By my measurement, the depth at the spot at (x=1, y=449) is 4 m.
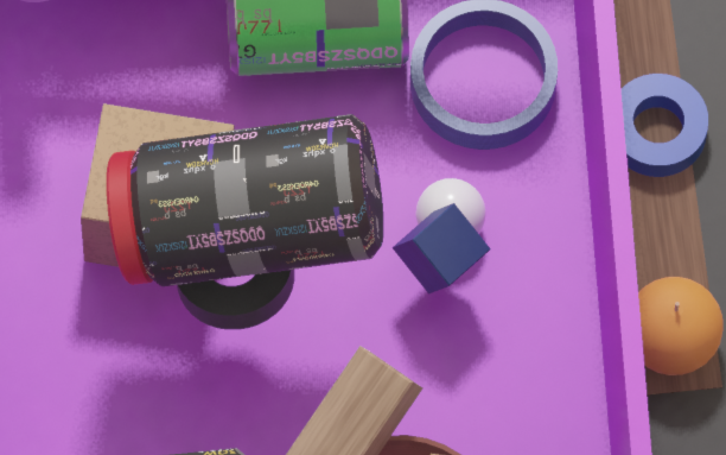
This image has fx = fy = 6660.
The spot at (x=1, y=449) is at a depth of 4 m.
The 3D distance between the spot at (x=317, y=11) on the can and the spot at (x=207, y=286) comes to 0.2 m.
